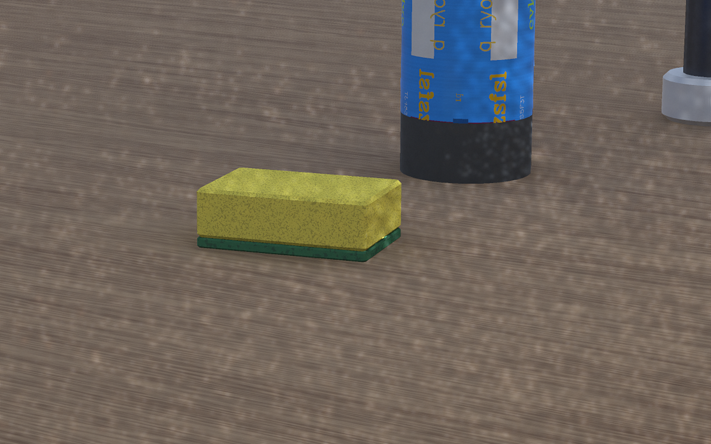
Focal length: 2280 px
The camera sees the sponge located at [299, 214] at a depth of 1.28 m.
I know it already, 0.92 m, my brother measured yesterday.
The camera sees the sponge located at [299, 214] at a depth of 0.92 m.
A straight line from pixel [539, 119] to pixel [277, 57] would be 0.26 m long.
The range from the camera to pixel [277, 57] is 1.43 m.
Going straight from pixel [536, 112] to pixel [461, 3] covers 0.21 m.
